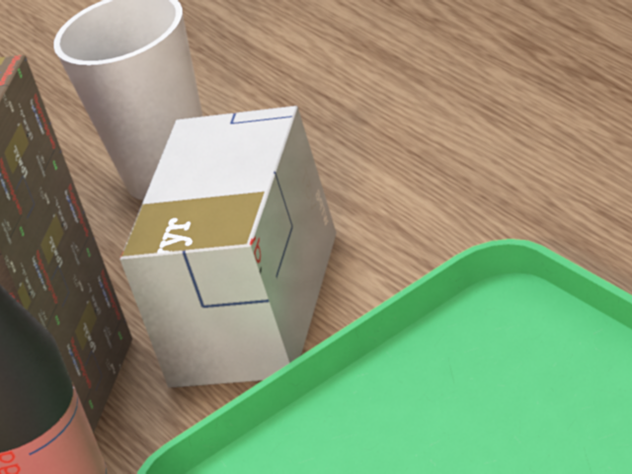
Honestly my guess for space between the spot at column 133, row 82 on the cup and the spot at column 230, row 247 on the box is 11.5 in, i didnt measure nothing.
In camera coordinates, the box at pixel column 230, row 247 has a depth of 43.6 in.
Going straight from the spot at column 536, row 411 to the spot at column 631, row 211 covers 6.2 in.
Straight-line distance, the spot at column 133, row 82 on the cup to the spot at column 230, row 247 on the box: 7.3 in.
